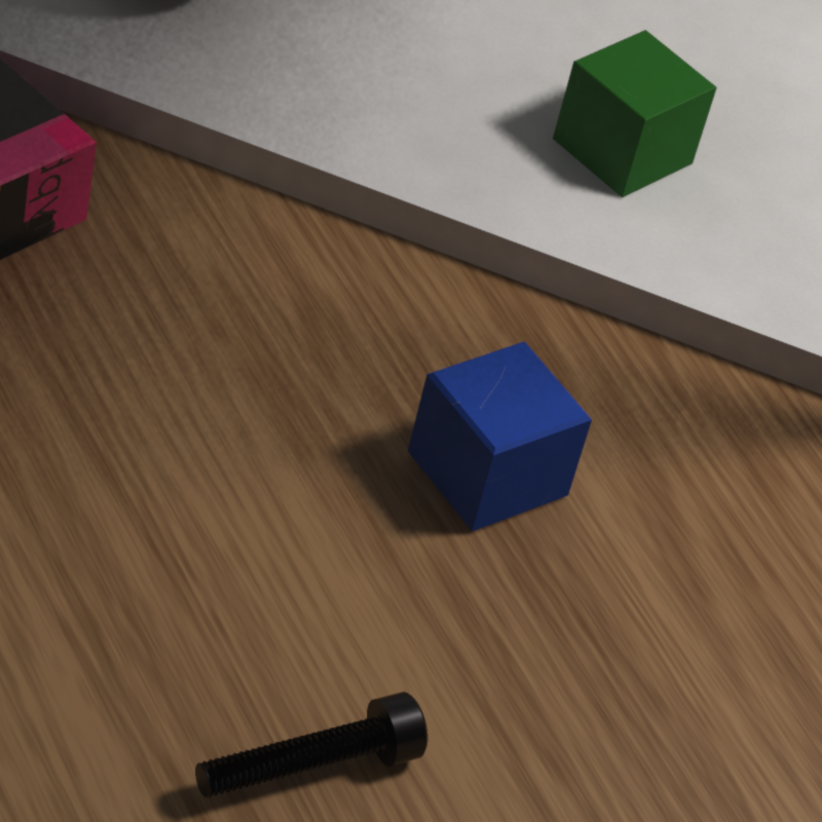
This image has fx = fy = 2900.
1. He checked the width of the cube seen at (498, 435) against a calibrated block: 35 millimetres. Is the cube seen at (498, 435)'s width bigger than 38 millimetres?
no
